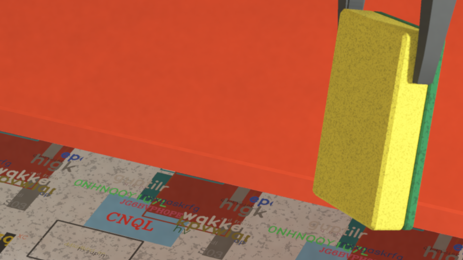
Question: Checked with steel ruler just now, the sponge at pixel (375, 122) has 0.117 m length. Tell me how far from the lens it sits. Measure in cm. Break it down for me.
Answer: Physical size ≈ 11.7 cm, as given
Edge pixels: (359, 221), (394, 17)
Size in pixels = √((394 − 359)² + (221 − 17)²) = 207 px
Focal length ≈ 1550 px
Depth = focal length × physical size ÷ size in pixels = 1550 × 11.7 ÷ 207 = 87.6 cm
